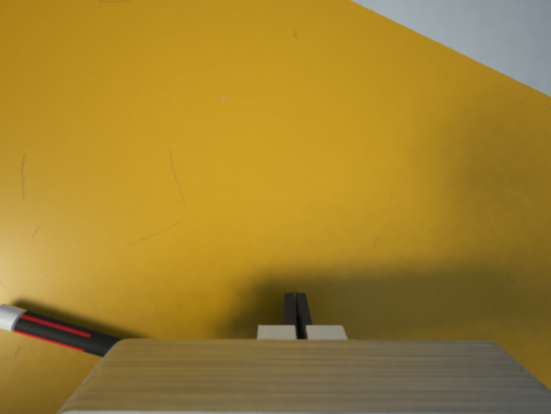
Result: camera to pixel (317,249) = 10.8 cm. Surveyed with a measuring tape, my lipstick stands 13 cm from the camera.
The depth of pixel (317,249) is 10.8 cm.
